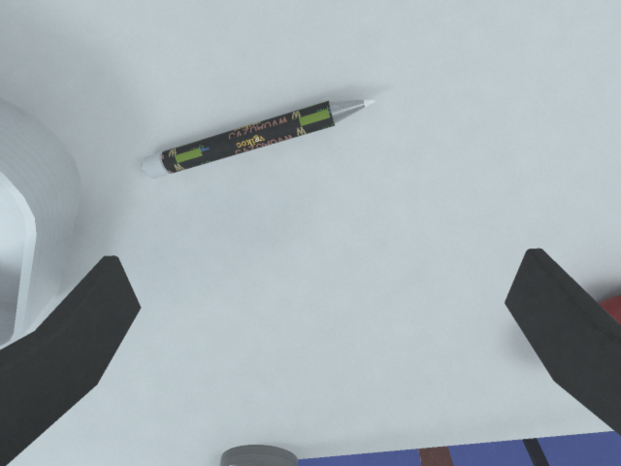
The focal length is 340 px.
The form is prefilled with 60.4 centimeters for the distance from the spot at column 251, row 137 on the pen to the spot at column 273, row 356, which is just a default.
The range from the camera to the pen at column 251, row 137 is 14.7 centimeters.
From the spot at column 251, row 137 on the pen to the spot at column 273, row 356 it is 18.4 centimeters.
